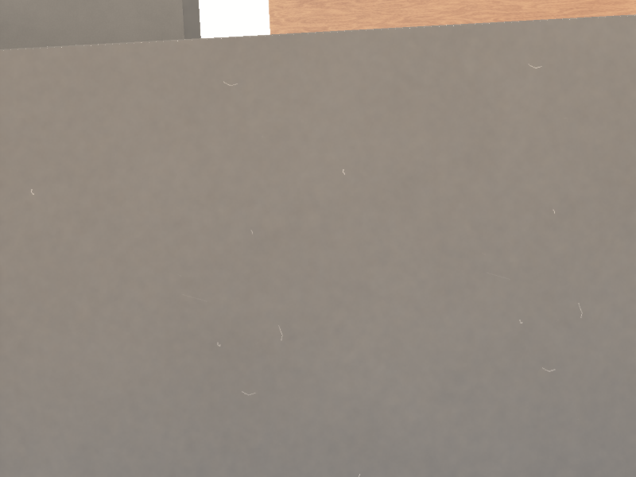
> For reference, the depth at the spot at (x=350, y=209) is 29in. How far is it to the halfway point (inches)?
14.5in
